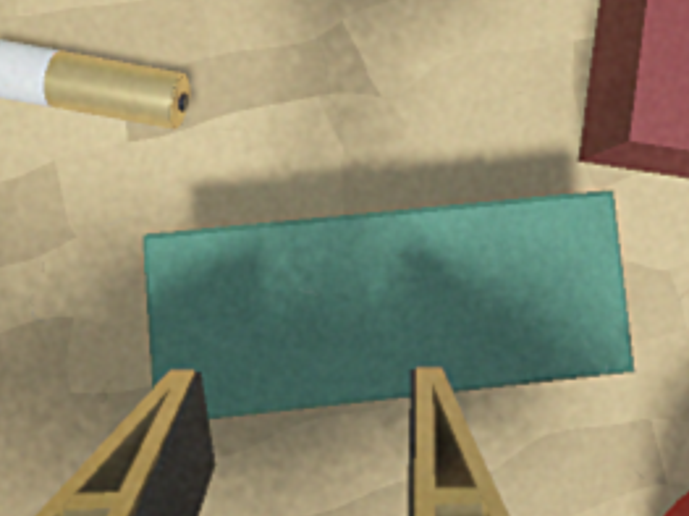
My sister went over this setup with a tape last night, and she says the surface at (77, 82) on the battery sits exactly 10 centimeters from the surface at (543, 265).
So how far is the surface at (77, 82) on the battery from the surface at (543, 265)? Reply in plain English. I get 10 centimeters.
